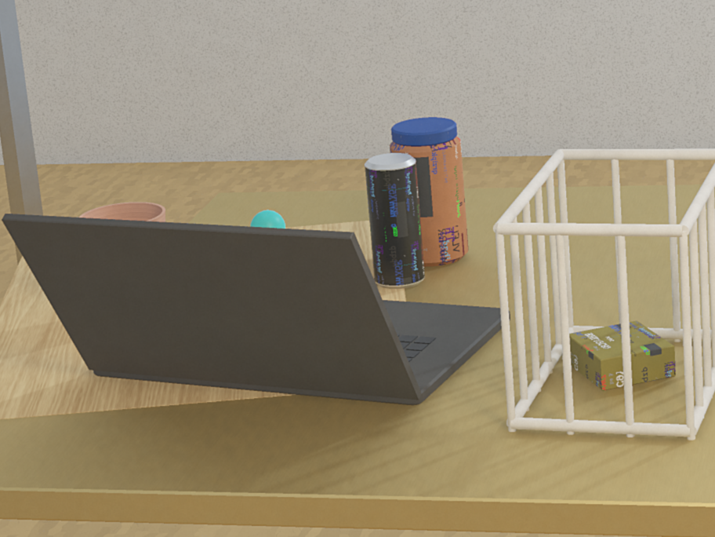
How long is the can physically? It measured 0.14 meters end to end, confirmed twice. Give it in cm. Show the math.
Actual span = 14.0 cm (your figure)
No estimate is needed, so the answer is 14.0 cm.
